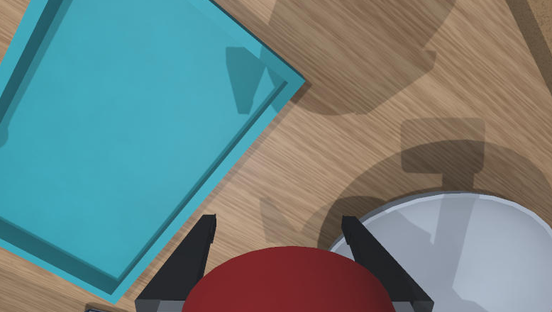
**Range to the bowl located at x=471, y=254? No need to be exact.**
About 11 inches.

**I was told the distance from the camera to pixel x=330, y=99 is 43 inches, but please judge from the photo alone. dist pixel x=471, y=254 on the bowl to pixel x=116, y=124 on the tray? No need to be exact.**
About 12 inches.

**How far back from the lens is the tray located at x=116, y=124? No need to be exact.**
9 inches.

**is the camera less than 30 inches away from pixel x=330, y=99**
Yes.

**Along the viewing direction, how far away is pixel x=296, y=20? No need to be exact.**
It's about 8 inches away.

